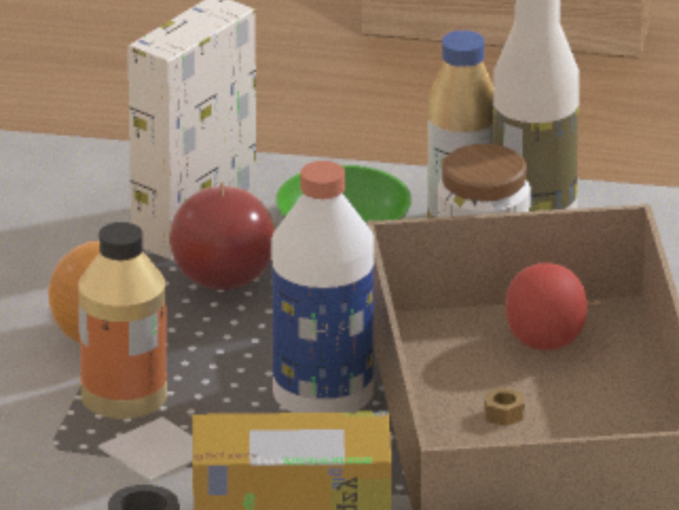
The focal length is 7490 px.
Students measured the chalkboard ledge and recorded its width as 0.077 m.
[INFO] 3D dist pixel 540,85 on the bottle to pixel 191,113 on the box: 0.25 m
